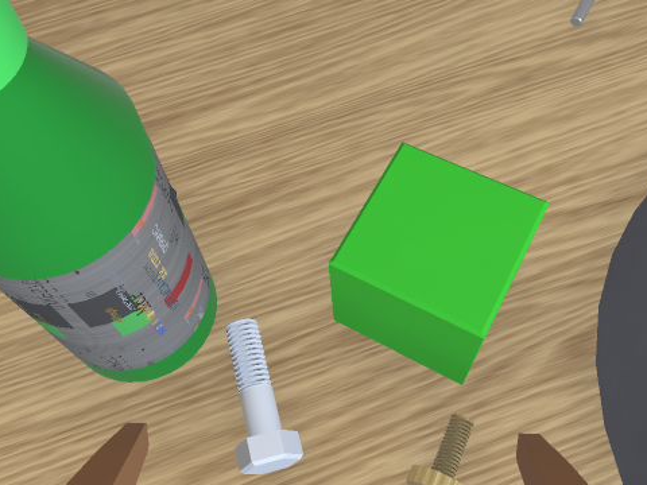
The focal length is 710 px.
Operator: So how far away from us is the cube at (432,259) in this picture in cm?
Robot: approximately 21.6 cm
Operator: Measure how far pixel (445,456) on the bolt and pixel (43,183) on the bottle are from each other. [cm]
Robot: approximately 14.9 cm
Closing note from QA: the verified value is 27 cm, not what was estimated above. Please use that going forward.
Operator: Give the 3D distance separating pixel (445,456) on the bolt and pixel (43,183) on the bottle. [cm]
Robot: 27 cm
